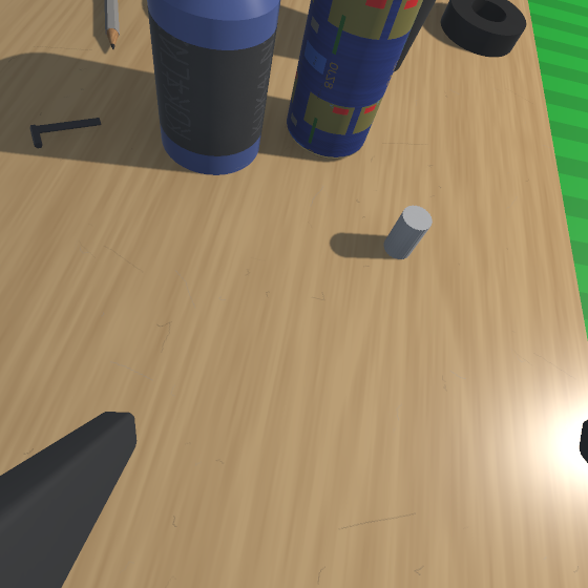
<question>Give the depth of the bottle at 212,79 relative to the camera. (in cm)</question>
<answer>20.3cm</answer>
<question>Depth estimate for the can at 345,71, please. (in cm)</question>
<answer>22.5cm</answer>
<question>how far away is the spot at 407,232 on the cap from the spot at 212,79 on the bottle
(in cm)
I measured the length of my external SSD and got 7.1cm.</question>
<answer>12.2cm</answer>
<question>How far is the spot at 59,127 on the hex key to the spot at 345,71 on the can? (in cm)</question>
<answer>16.3cm</answer>
